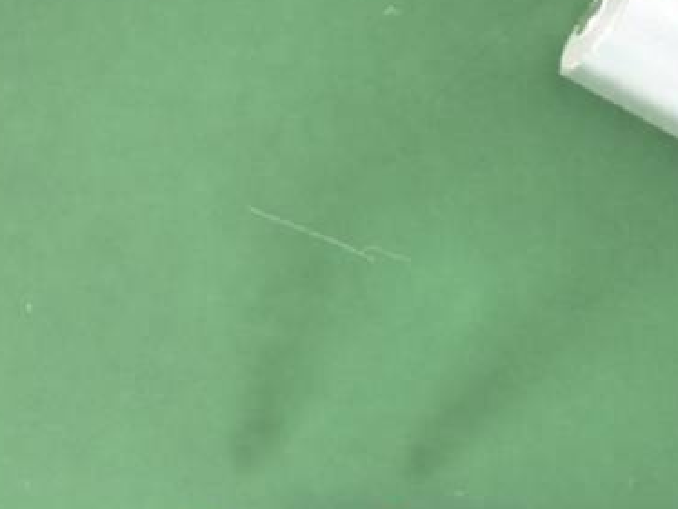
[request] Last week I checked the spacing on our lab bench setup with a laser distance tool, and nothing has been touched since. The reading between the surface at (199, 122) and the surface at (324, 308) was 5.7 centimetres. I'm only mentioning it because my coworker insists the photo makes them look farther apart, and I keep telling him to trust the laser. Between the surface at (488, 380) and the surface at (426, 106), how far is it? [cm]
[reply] 7.4
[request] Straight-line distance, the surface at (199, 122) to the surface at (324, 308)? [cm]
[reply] 5.7
